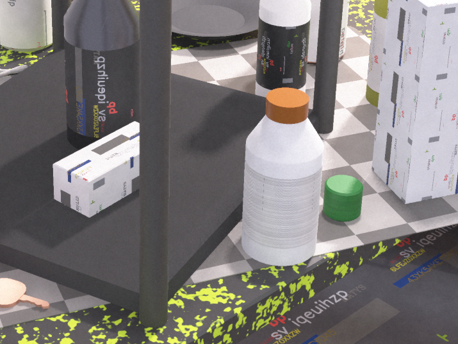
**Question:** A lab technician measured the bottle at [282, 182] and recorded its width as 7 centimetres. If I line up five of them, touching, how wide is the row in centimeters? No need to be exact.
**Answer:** 35 centimetres.

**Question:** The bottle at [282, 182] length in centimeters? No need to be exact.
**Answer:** Roughly 17 centimetres.

